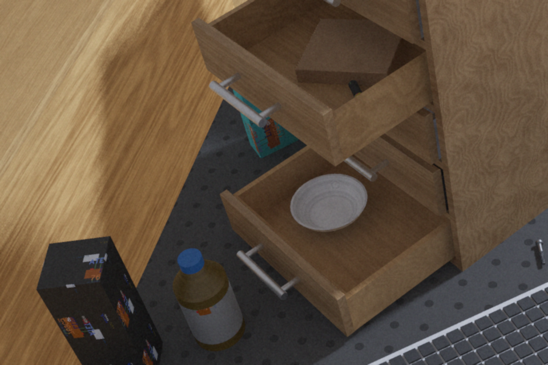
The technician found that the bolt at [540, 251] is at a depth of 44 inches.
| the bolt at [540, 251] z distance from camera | 44 inches. |
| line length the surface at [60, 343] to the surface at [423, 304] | 23 inches. |
